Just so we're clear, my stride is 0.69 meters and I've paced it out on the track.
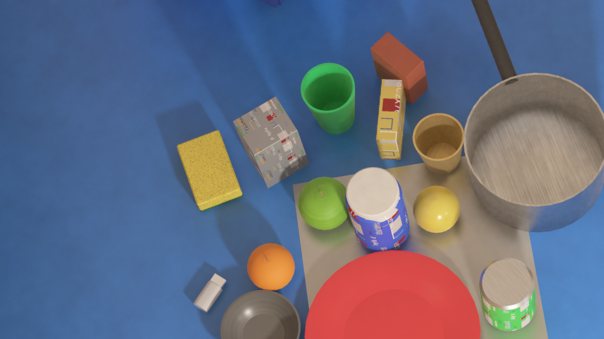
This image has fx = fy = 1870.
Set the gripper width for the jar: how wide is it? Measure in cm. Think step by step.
Distance ≈ 256.2 cm
Opposite edges: (350, 216), (404, 203)
Apparent size = sqrt((404 - 350)^2 + (216 - 203)^2) = 56 px
Actual size = distance * apparent size / focal length = 256.2 * 56 / 1870 = 7.7 cm
